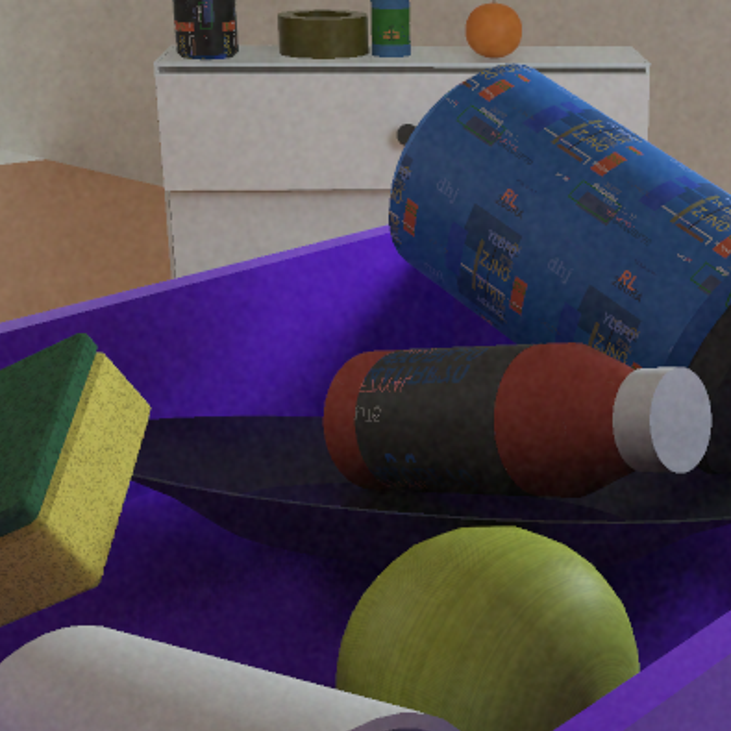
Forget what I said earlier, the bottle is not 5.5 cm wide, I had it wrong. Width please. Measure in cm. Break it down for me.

Depth ≈ 46.1 cm
Edges: (517, 345), (517, 495)
Size in the image = 495 − 345 = 150 px
Focal length ≈ 1540 px
True size = depth × size in the image / focal length = 46.1 × 150 / 1540 = 4.5 cm
